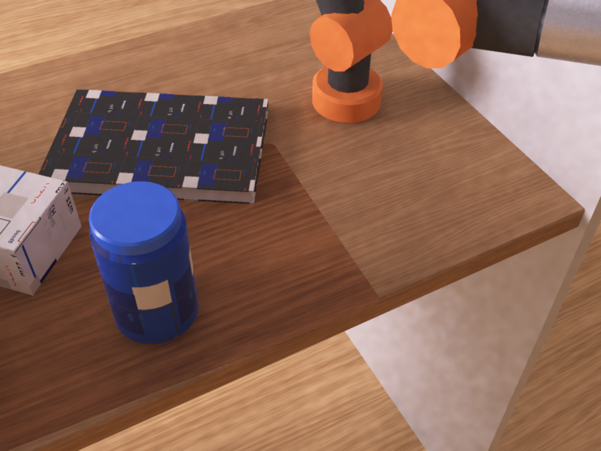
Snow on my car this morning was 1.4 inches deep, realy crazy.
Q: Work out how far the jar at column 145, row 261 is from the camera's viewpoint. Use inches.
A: The distance from the camera to the jar at column 145, row 261 is 23 inches.
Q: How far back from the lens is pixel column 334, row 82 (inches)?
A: Measured from the camera, pixel column 334, row 82 is 34.5 inches away.
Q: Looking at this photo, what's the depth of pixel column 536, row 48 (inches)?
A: Pixel column 536, row 48 sits 22 inches from the camera.
